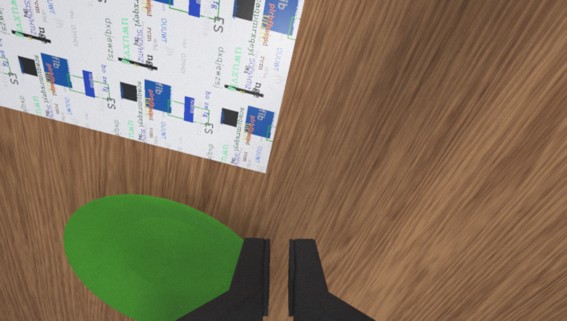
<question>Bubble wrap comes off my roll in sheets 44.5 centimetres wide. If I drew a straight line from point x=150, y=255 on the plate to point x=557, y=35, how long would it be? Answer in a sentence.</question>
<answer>I'd say 37.3 centimetres.</answer>
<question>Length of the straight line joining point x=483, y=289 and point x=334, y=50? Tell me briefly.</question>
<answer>Looks like 26.5 centimetres.</answer>
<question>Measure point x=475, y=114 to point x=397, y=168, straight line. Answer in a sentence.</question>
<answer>My estimate is 6.3 centimetres.</answer>
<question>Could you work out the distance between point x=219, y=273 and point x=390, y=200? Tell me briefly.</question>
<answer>Somewhere around 19.1 centimetres.</answer>
